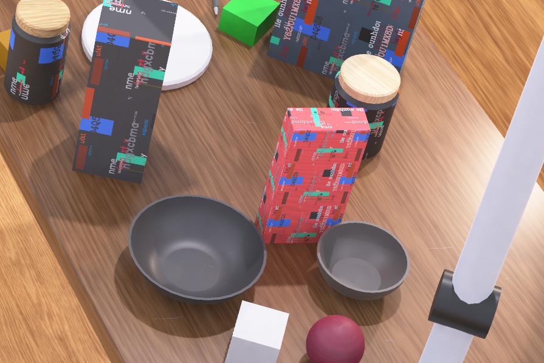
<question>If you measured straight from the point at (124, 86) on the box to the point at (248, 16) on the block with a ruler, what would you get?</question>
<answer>0.33 m</answer>
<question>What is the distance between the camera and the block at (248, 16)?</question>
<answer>2.4 m</answer>
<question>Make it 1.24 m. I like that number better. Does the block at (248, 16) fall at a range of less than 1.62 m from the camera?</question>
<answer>no</answer>
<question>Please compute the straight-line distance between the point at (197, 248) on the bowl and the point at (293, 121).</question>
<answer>0.19 m</answer>
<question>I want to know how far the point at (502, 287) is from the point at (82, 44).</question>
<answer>0.58 m</answer>
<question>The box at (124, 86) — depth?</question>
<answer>2.11 m</answer>
